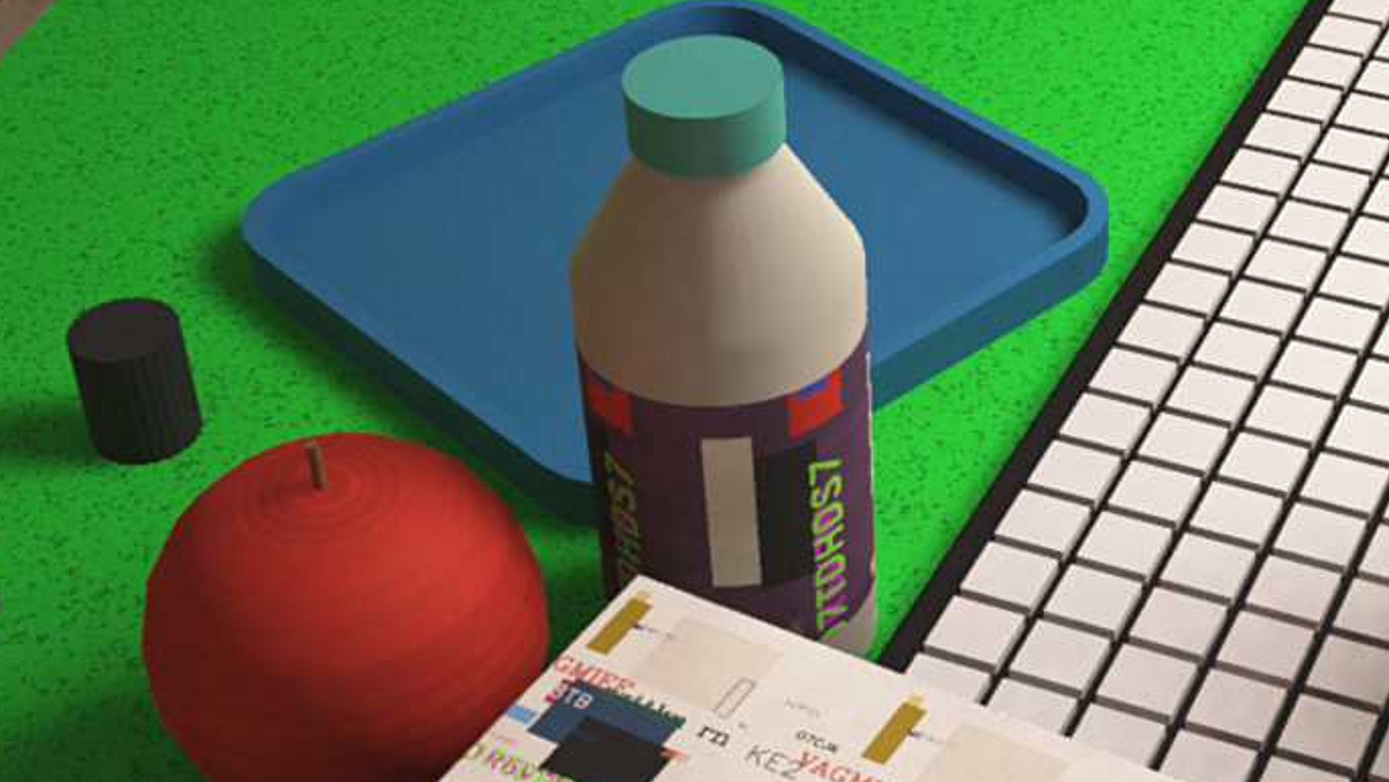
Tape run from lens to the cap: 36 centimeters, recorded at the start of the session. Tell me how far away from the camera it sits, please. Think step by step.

Depth ≈ 36.0 cm (your figure)
Answer: 36.0 cm
